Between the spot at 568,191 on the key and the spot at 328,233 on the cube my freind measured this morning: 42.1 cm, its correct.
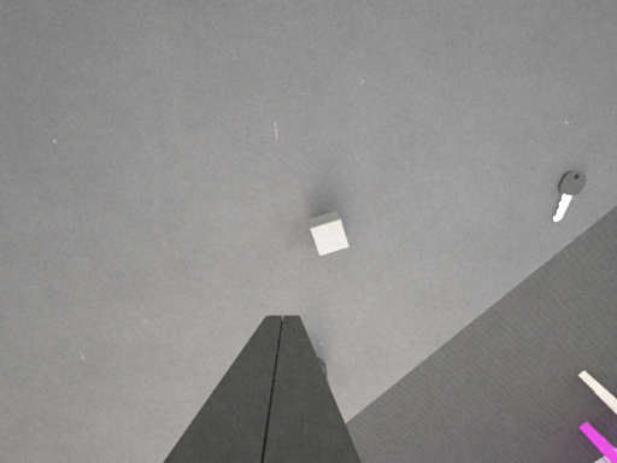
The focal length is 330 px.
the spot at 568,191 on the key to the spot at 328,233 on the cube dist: 42.1 cm
